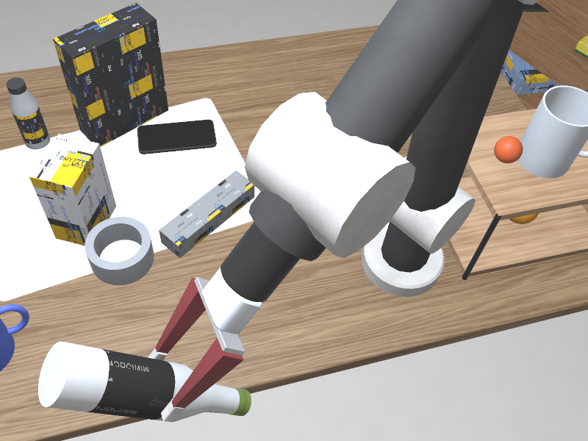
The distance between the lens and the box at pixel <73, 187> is 93 cm.
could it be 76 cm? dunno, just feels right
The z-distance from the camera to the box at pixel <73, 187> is 93 cm.
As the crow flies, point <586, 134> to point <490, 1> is 46 cm.
